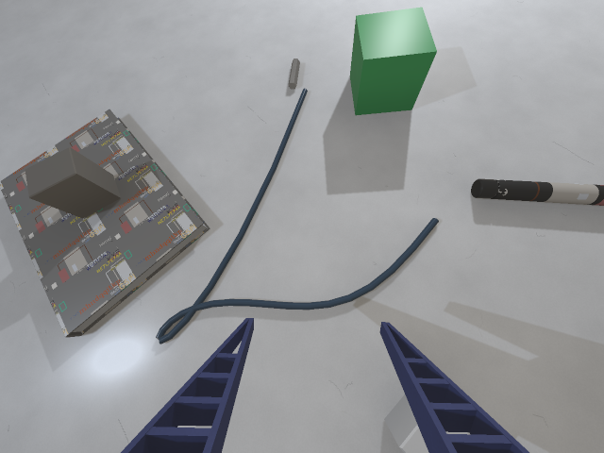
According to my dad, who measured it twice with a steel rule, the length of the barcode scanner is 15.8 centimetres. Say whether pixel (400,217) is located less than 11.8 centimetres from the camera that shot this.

No

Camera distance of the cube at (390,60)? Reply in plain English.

Roughly 17.1 centimetres.

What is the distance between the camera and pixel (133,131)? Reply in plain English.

23.8 centimetres or so.

